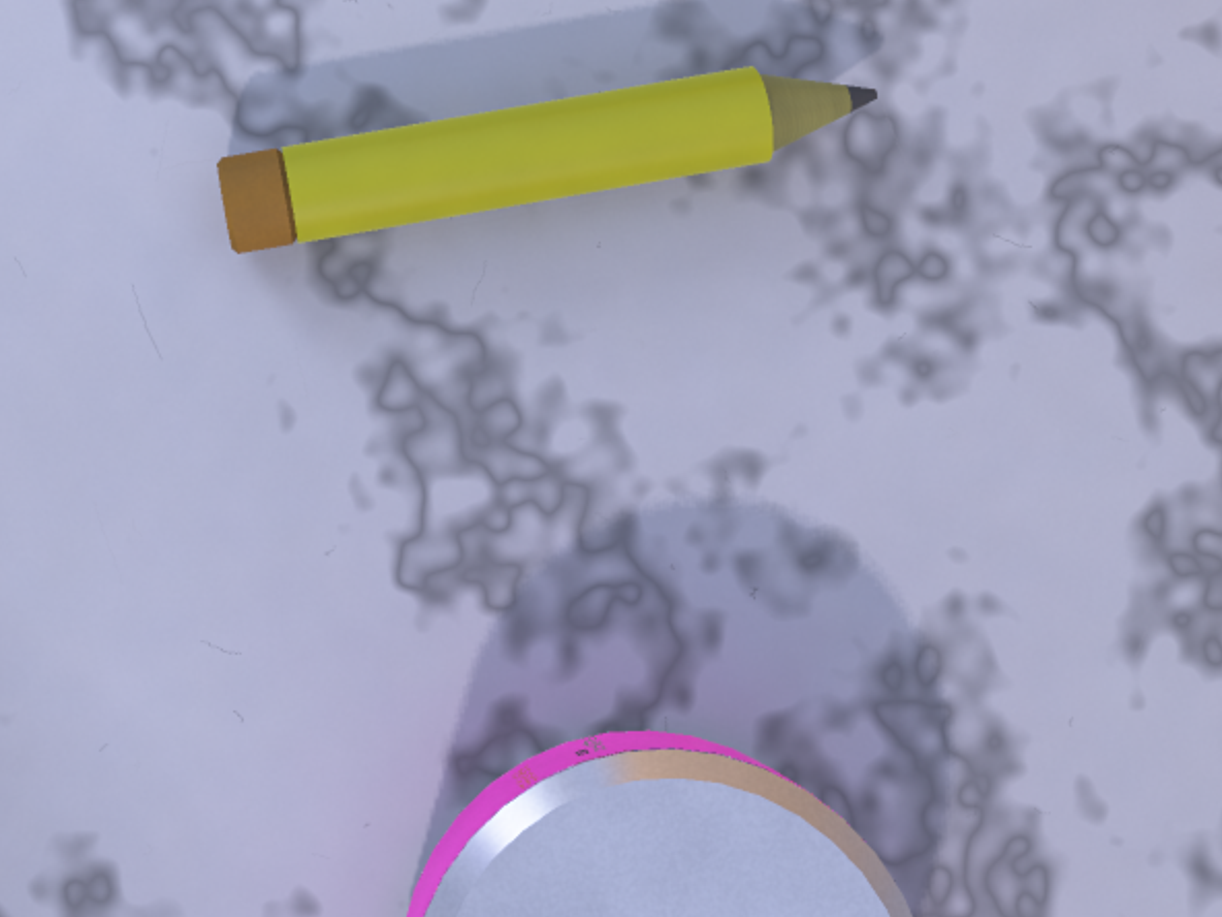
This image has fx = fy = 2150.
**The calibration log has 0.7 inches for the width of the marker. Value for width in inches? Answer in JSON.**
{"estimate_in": 0.7}

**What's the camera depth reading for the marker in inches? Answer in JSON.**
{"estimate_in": 15.7}

